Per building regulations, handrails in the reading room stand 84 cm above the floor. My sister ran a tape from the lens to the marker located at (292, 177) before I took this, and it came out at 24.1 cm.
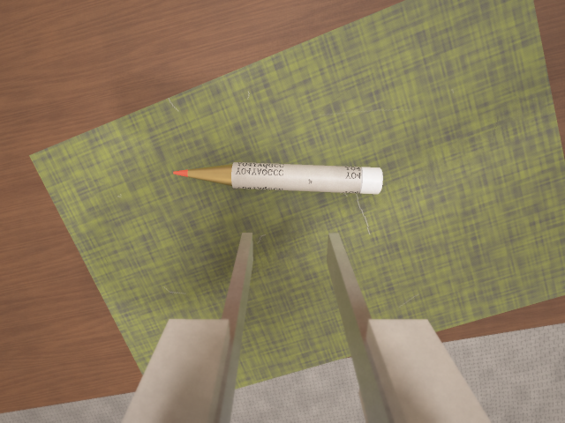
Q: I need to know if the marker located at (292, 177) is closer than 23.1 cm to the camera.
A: no
